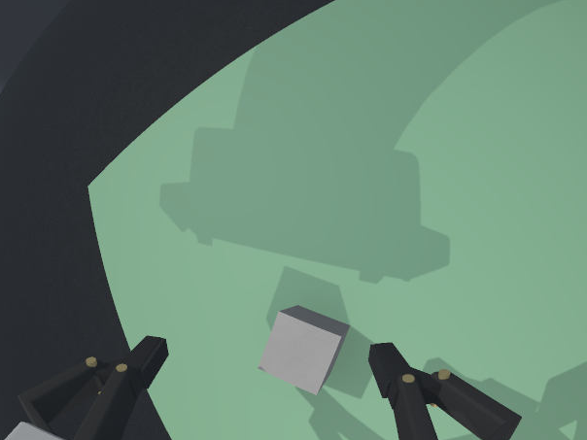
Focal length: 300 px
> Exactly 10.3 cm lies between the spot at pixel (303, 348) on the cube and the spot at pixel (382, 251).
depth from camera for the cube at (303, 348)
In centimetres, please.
20.3
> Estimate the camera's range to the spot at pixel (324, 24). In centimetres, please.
30.6
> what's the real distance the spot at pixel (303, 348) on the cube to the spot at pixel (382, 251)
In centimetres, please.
10.3
